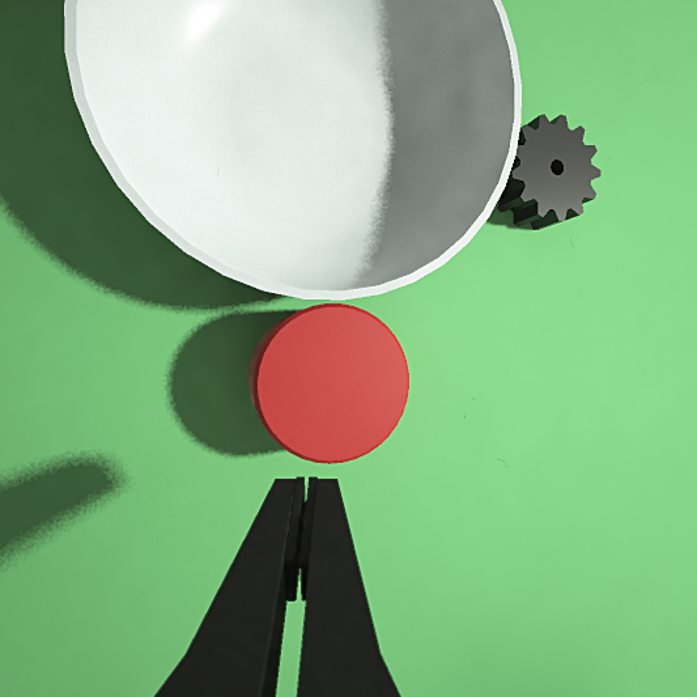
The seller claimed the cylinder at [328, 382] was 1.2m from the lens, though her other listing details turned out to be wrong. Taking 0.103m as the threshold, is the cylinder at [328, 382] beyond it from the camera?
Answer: yes
